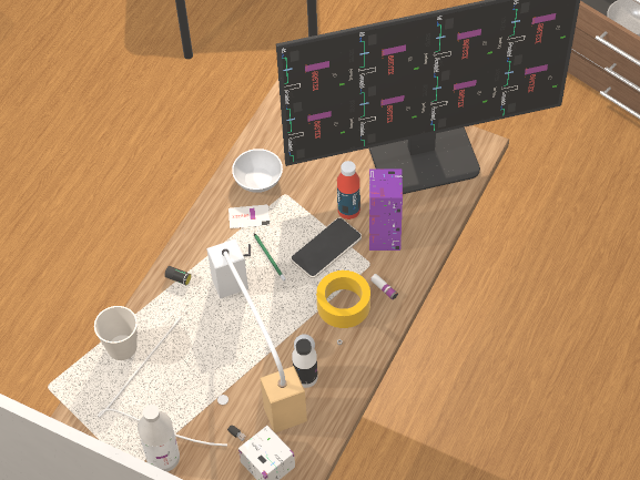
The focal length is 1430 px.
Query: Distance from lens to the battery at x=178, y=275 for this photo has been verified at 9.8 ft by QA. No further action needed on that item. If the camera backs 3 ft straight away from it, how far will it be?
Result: Going by the figure you gave, it's 12.8 ft.
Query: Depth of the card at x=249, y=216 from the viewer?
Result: 10.2 ft from the camera.
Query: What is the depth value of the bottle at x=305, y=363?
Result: The camera is 9.1 ft from the bottle at x=305, y=363.
